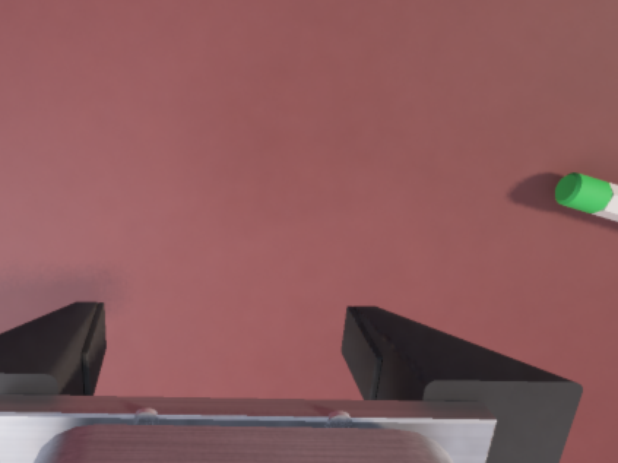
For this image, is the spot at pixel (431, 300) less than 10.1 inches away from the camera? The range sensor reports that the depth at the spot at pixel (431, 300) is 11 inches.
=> nope
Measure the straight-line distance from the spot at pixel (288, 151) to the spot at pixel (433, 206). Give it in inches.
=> approx. 2.8 inches
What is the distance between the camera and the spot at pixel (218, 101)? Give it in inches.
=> approx. 9.1 inches
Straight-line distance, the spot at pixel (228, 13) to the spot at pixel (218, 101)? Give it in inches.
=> approx. 1.4 inches
